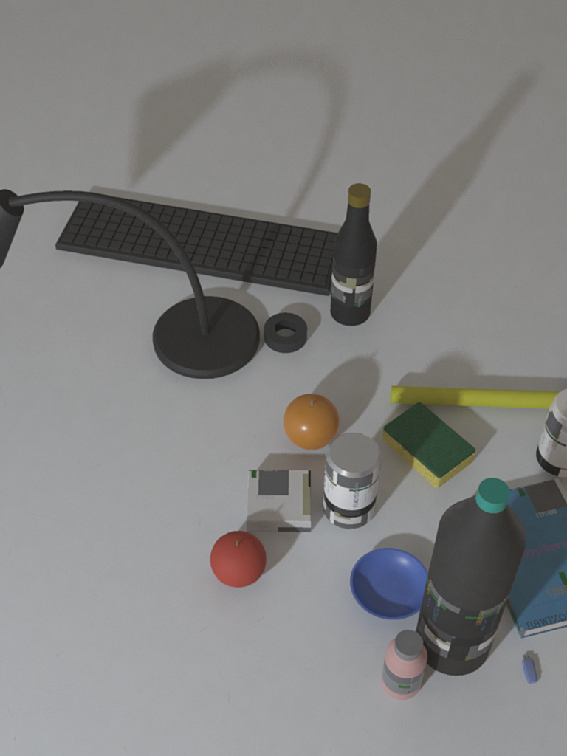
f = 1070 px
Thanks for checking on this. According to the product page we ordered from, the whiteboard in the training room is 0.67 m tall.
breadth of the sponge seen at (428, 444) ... 0.07 m
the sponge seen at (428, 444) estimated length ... 0.11 m
